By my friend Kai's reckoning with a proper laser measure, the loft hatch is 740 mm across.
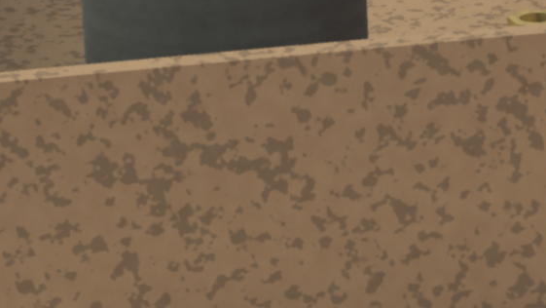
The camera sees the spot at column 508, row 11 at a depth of 974 mm.
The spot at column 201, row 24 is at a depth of 744 mm.
